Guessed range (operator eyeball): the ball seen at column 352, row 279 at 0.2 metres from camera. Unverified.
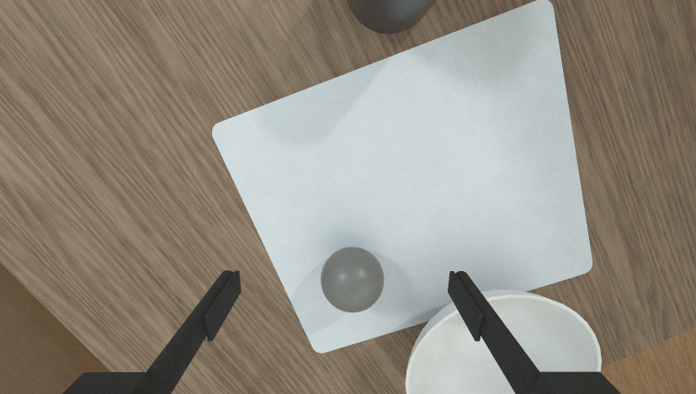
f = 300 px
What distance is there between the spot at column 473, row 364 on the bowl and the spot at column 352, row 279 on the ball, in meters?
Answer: Approximately 0.19 metres.
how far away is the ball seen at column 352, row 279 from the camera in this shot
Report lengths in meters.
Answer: Approximately 0.24 metres.
